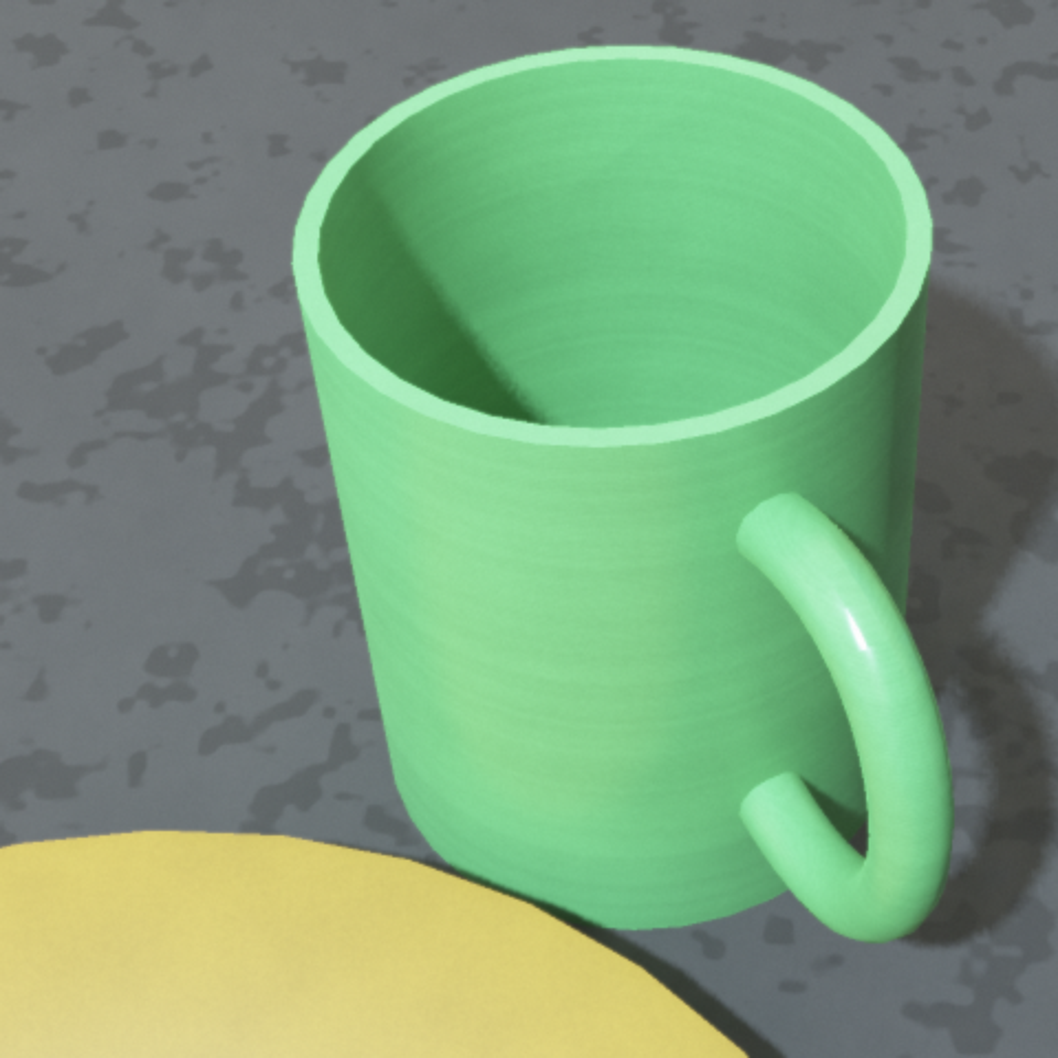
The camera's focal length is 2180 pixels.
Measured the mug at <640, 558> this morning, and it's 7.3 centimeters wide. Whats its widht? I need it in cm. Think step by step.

Actual size = 7.3 cm (given)
There's nothing to calculate: the width is 7.3 cm.
